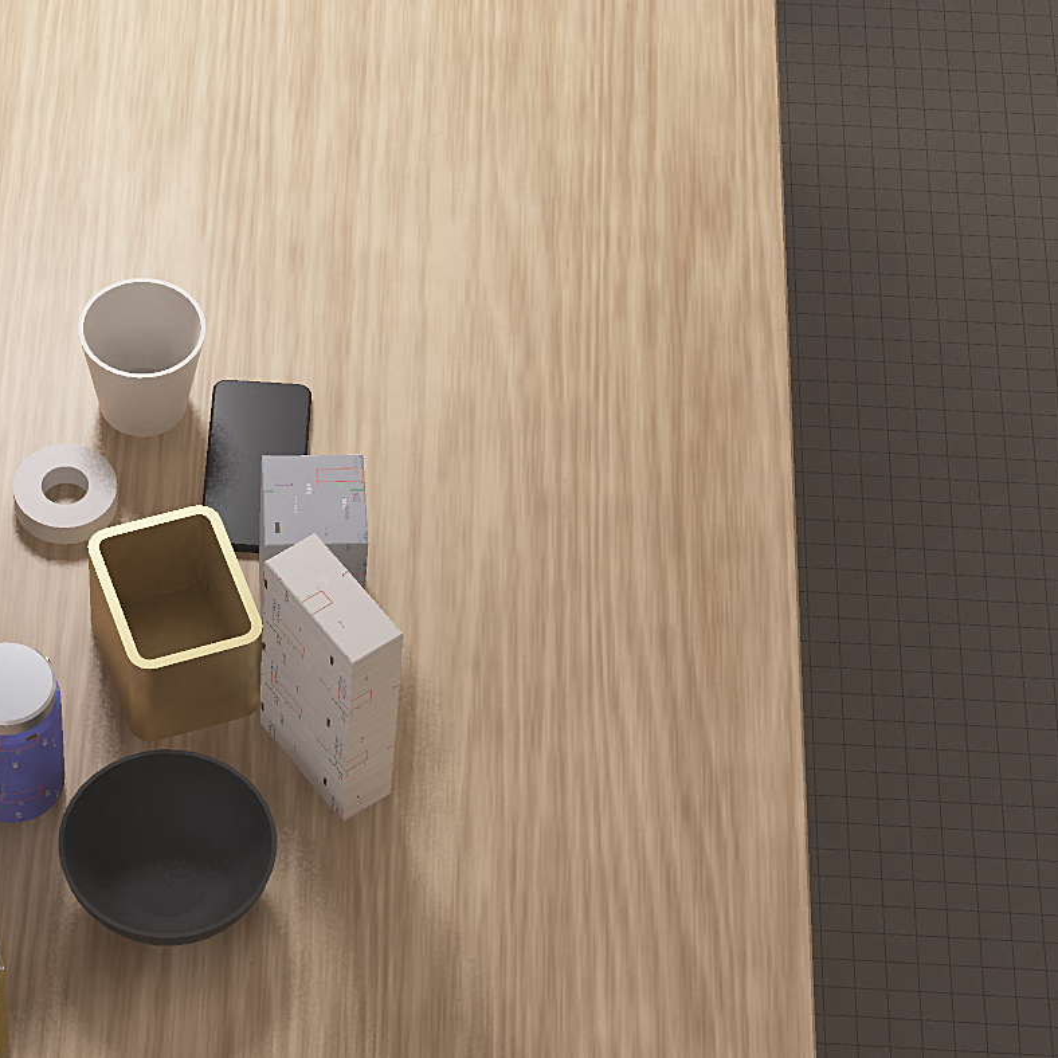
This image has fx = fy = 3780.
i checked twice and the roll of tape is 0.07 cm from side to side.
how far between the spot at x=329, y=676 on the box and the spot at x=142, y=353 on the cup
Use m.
0.39 meters
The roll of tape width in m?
I think there's been a mix-up: it looks like 0.07 meters, not 0.07 cm.
